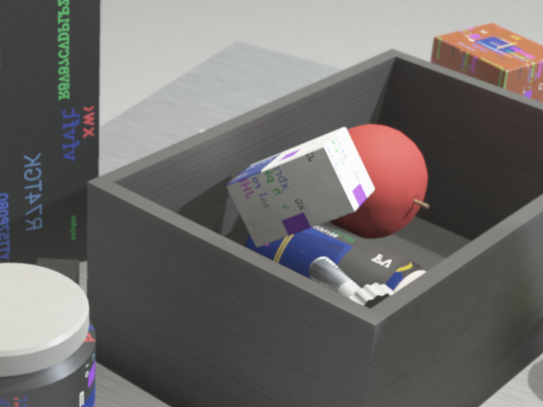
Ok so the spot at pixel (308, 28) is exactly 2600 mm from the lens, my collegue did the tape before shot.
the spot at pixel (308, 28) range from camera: 2600 mm
